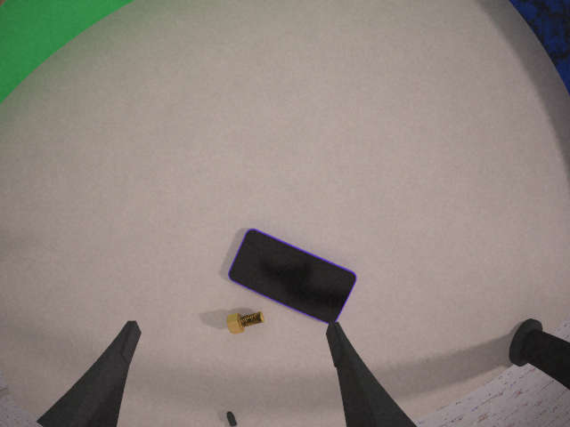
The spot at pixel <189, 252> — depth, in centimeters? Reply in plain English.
Maybe 34.2 centimeters.
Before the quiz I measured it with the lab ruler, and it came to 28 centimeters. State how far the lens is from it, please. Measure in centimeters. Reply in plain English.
You said it's 28 centimeters.
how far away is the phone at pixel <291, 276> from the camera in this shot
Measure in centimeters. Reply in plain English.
26.7 centimeters from the camera.
